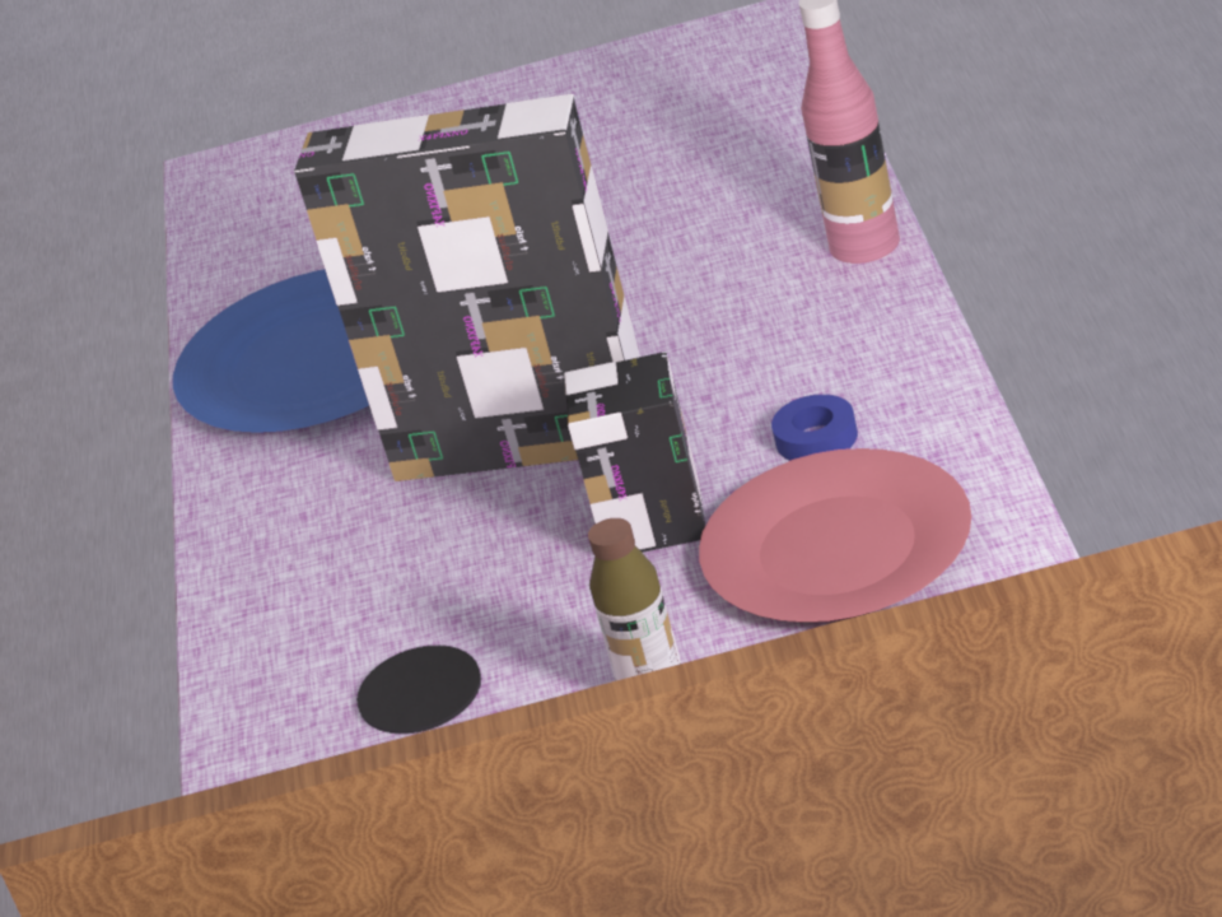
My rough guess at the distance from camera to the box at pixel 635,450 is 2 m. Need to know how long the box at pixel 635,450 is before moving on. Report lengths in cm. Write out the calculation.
Depth: about 208.3 cm
Edge pixels: (612, 364), (656, 548)
Size in the image = sqrt((656 - 612)^2 + (548 - 364)^2) = 189 px
Focal length: about 2830 px
True size = depth * size in the image / focal length = 208.3 * 189 / 2830 = 13.9 cm
